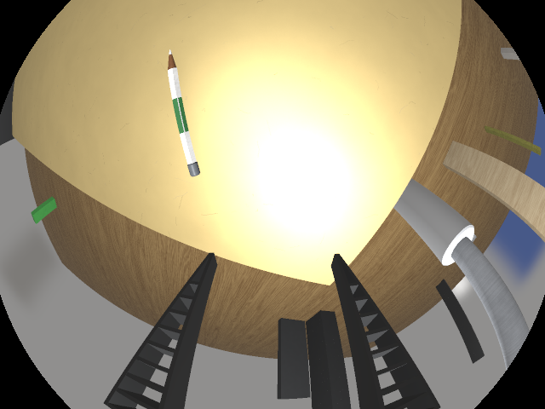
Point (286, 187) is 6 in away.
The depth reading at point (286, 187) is 6 in.
